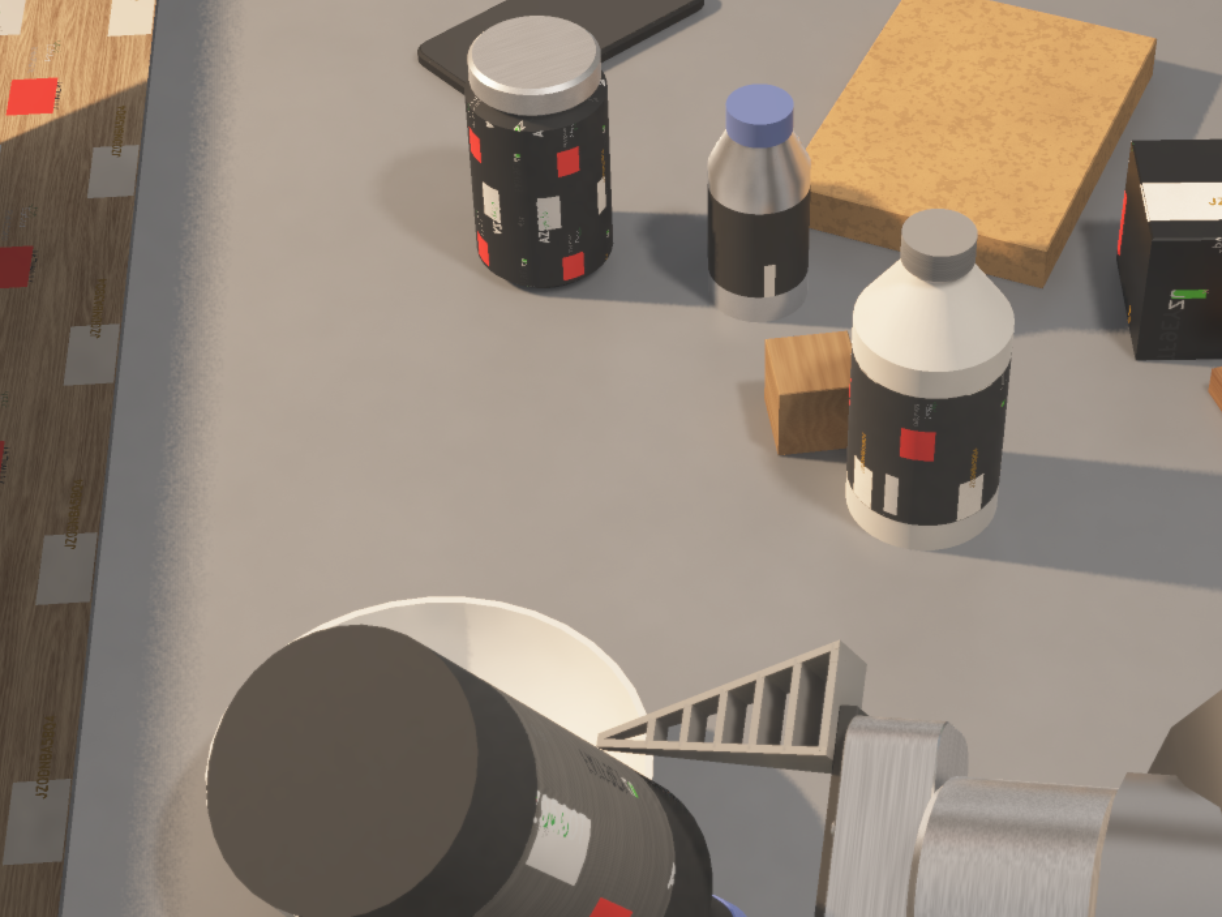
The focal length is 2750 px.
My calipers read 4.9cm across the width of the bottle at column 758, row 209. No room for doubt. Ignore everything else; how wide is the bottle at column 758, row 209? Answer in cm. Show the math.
Physical size = 4.9 cm (given)
Answer: 4.9 cm
